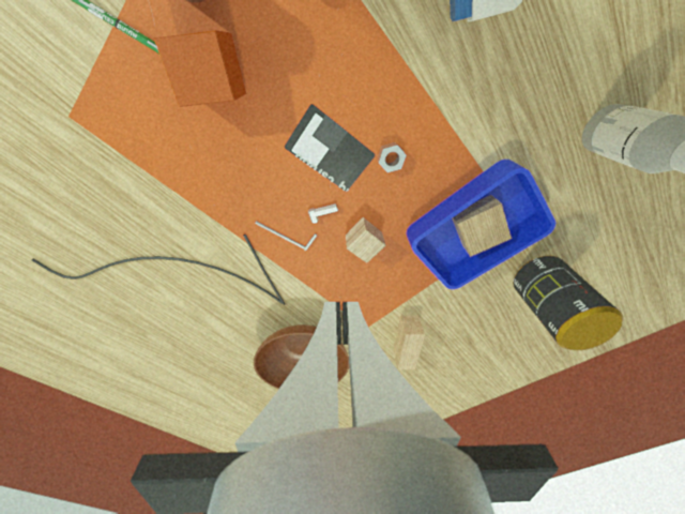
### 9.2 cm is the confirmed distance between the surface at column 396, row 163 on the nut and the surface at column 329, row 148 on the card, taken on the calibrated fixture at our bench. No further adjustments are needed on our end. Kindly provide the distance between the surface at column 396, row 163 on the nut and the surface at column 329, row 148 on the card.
It comes to 9.2 cm.

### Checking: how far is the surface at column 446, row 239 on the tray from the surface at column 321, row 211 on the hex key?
I get 20.7 cm.

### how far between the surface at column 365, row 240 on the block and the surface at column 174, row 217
Straight line: 28.4 cm.

